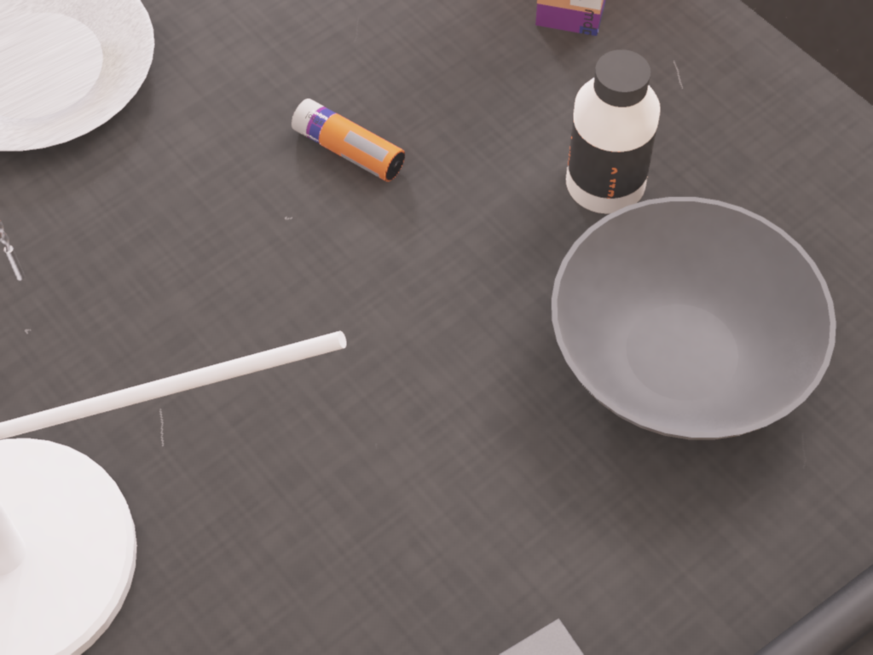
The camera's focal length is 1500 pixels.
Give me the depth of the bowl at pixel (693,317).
845 millimeters
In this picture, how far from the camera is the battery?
892 millimeters
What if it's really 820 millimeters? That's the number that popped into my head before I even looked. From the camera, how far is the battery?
892 millimeters
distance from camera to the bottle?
827 millimeters
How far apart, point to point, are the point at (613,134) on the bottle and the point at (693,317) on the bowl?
113 millimeters
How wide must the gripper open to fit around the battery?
20 millimeters
